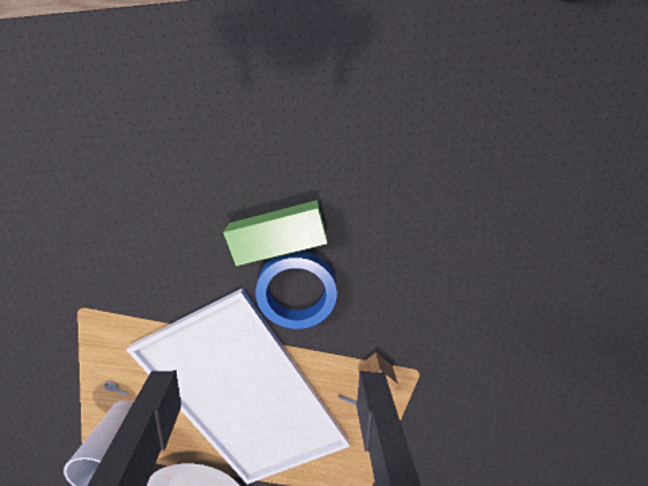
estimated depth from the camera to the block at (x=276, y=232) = 16in
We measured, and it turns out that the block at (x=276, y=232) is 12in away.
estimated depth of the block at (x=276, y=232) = 12in
